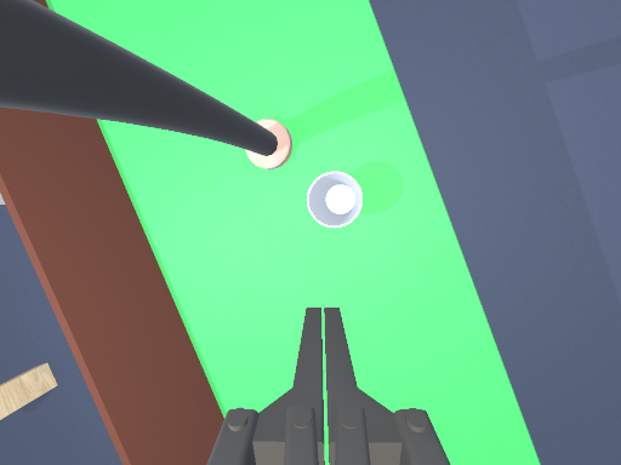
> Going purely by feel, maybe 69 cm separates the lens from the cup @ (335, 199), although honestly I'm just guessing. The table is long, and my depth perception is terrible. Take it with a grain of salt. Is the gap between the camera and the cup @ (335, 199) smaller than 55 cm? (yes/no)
Yes.
